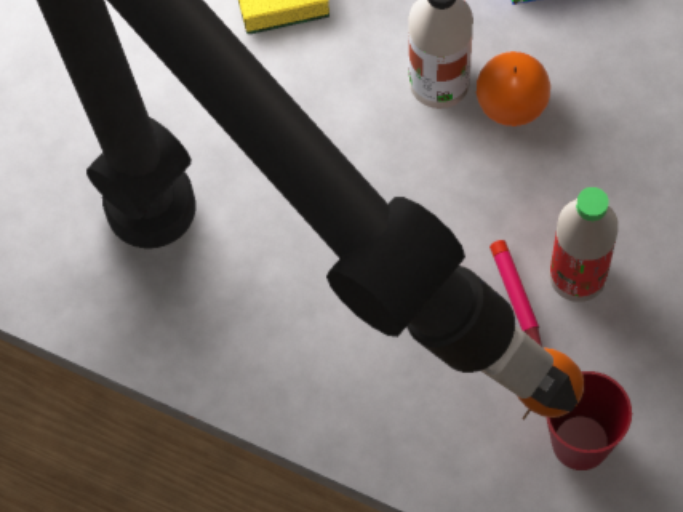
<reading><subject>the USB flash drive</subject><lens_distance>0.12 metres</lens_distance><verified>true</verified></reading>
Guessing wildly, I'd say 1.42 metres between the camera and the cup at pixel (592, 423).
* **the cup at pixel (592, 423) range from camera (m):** 1.93
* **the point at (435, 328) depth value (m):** 1.48
